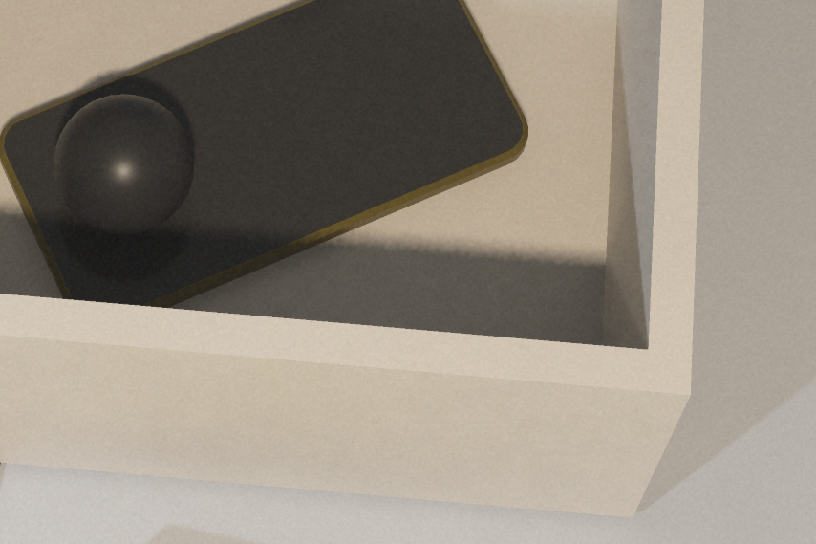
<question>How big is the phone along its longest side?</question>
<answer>15.6 cm</answer>
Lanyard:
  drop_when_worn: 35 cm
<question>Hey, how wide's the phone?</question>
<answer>7.6 cm</answer>
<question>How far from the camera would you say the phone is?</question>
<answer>104.7 cm</answer>
